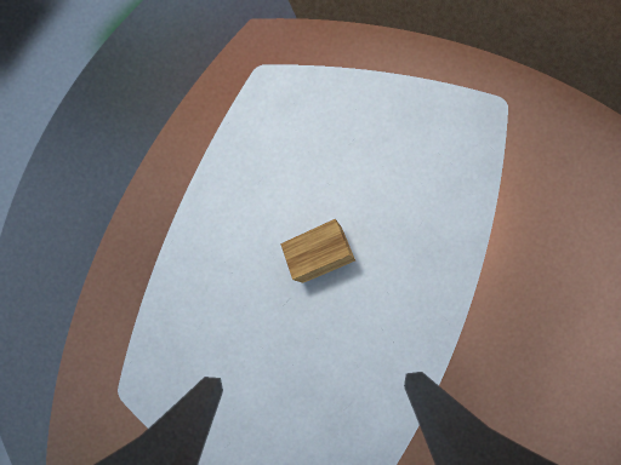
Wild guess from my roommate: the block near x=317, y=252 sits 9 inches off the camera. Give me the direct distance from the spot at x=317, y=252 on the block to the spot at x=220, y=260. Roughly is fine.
5 inches.

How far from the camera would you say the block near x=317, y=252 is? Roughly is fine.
11 inches.

